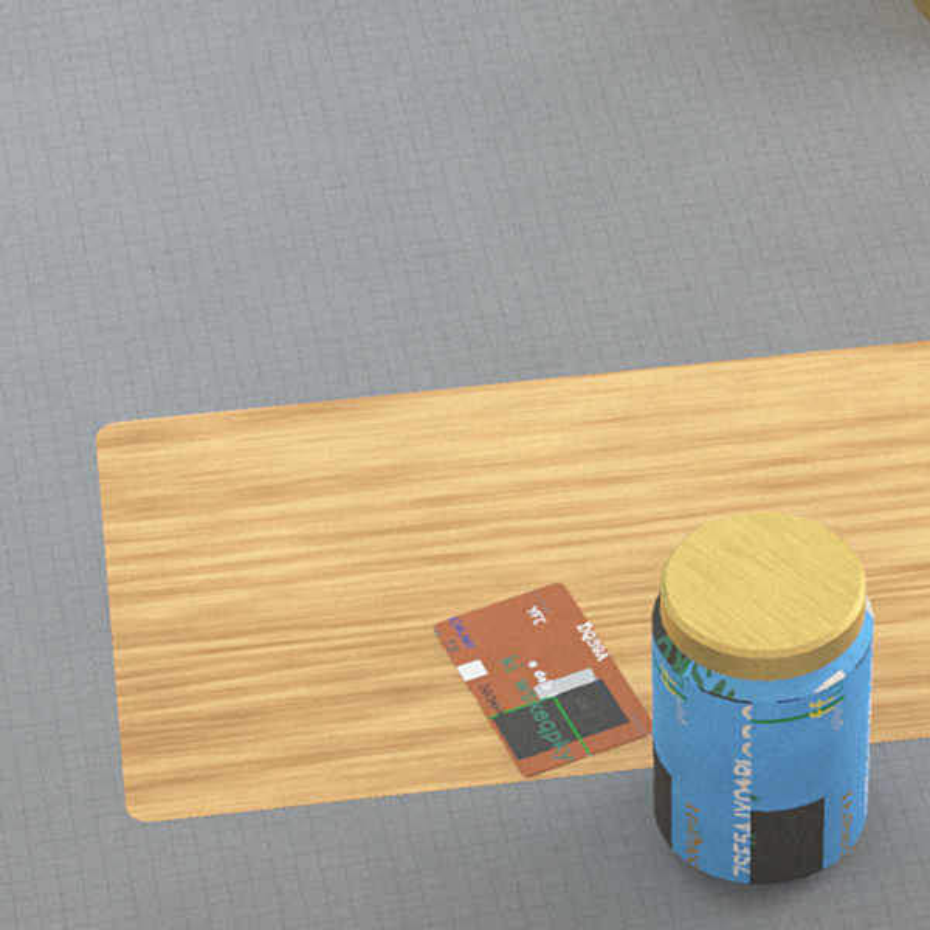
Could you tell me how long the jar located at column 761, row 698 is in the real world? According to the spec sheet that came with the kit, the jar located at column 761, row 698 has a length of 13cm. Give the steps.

True size = 13.0 cm, as given
No estimate is needed, so the answer is 13.0 cm.
